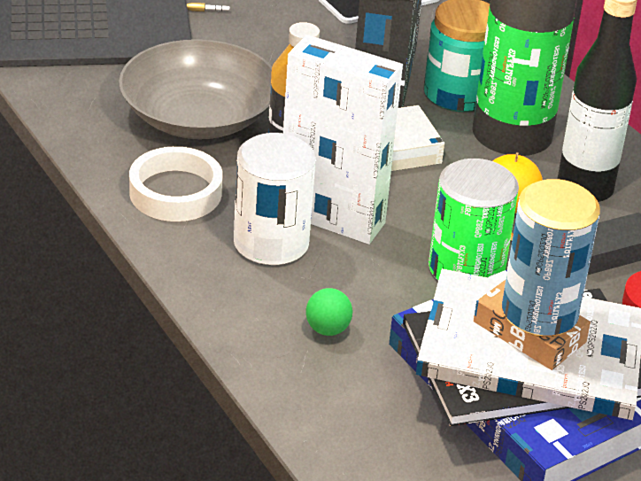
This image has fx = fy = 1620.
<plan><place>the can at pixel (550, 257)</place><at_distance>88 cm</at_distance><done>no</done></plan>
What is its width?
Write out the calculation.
Distance ≈ 133.5 cm
Edges: (511, 251), (589, 264)
Apparent size = √((589 − 511)² + (264 − 251)²) = 79 px
Real size = distance × apparent size ÷ focal length = 133.5 × 79 ÷ 1620 = 6.5 cm
